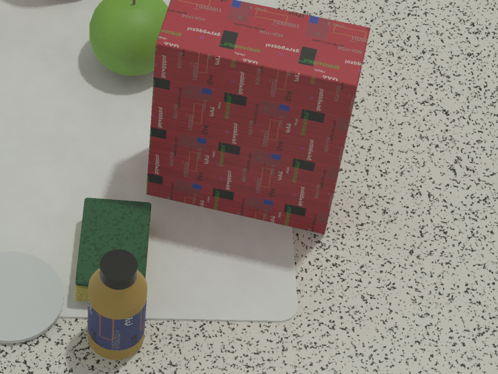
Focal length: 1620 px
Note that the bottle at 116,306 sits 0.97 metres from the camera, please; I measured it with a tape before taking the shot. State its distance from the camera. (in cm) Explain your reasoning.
Distance: about 97.0 cm (as stated)
So the depth is 97.0 cm.
